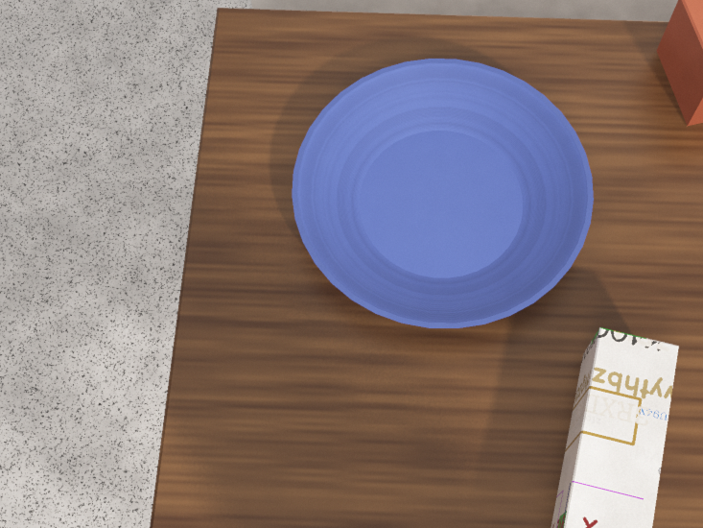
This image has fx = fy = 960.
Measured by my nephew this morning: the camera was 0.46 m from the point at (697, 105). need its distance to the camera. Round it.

0.46 m.

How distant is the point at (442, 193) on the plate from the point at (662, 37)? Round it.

Approximately 0.14 m.

